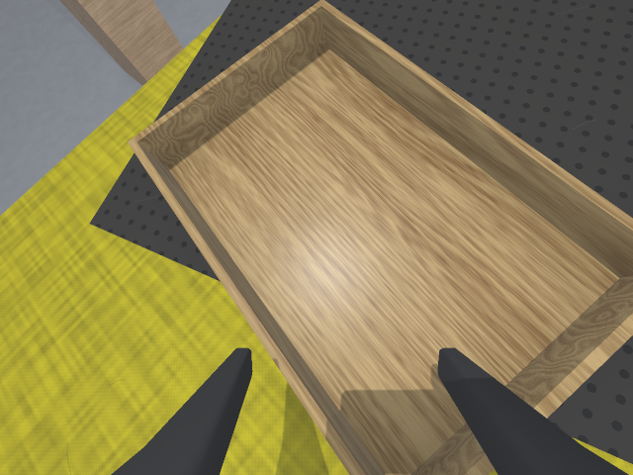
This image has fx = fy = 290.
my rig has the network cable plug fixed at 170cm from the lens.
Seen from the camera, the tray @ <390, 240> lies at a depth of 16cm.
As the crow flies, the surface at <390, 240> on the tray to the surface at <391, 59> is 11cm.
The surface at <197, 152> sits 20cm from the camera.
